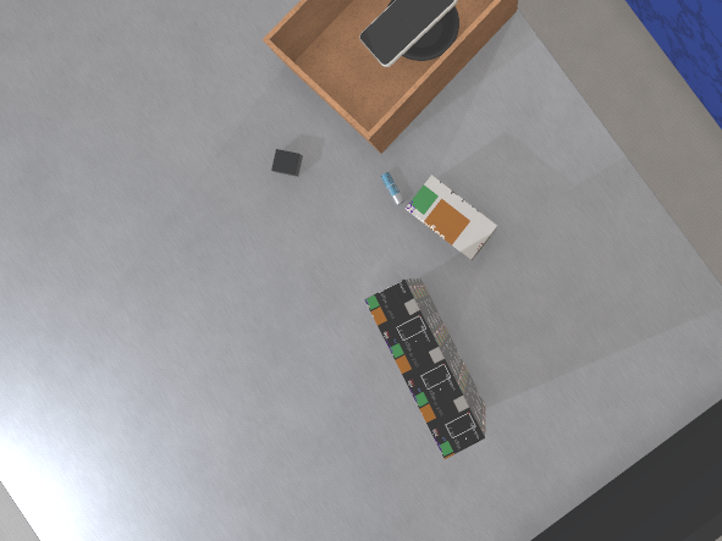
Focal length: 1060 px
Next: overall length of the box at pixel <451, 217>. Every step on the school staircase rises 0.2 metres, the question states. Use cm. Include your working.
Depth ≈ 150.8 cm
Edges: (419, 192), (484, 243)
Size in pixels = √((484 − 419)² + (243 − 192)²) = 83 px
Actual size = depth × size in pixels / focal length = 150.8 × 83 / 1060 = 11.8 cm
